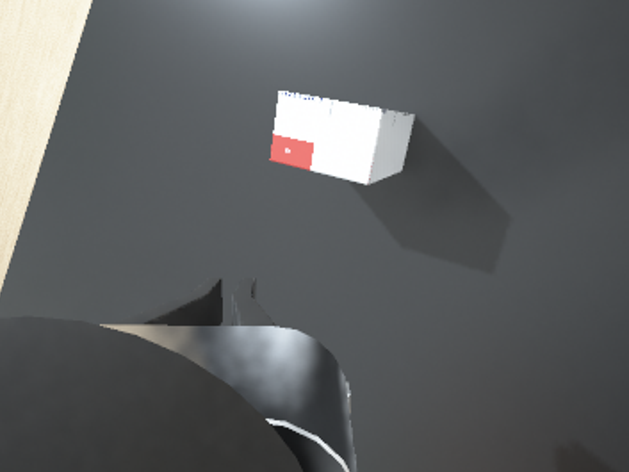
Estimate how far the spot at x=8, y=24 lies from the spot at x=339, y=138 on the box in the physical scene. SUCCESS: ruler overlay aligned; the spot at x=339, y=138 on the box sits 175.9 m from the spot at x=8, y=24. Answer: That 175.9 m doesn't fit this picture. I'd estimate 175.9 centimetres.
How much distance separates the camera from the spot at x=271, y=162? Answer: roughly 36.7 centimetres
